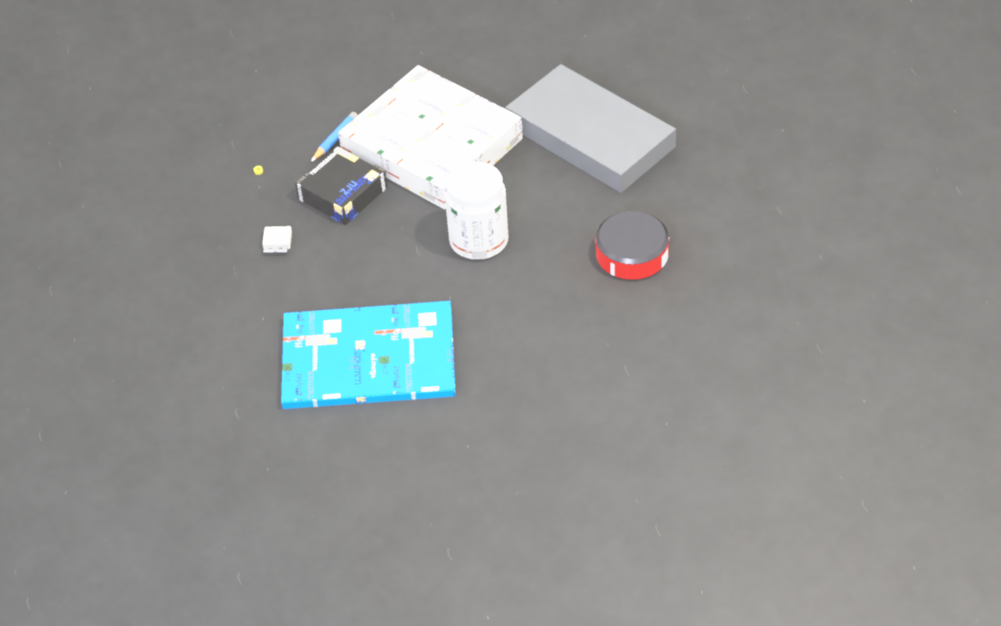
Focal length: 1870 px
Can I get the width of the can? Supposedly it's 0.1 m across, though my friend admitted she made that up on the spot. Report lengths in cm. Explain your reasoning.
Distance from the camera ≈ 216.5 cm
Edge pixels: (596, 245), (668, 245)
Size in the image = 668 - 596 = 72 px
Physical size = distance from the camera × size in the image / focal length = 216.5 × 72 / 1870 = 8.3 cm
